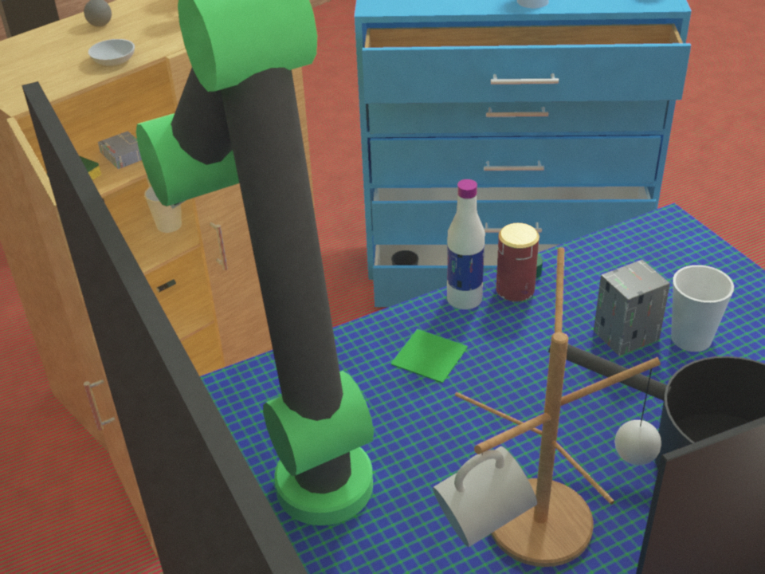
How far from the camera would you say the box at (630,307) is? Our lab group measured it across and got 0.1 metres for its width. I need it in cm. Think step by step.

Actual span = 10.0 cm (given)
Edges: (596, 303), (663, 312)
Span in pixels = √((663 − 596)² + (312 − 303)²) = 68 px
Focal length ≈ 1000 px
Depth = focal length × actual span / span in pixels = 1000 × 10.0 / 68 = 147.1 cm
